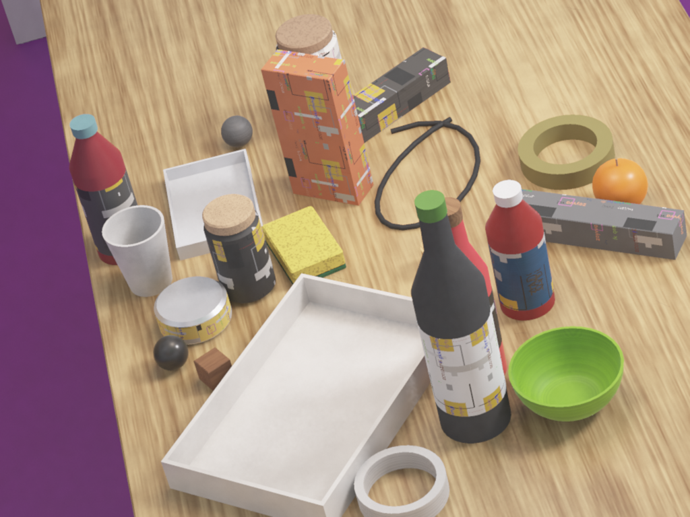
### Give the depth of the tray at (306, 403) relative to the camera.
Roughly 245 cm

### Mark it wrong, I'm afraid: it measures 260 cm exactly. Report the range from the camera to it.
260 cm

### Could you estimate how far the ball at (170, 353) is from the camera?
Roughly 266 cm

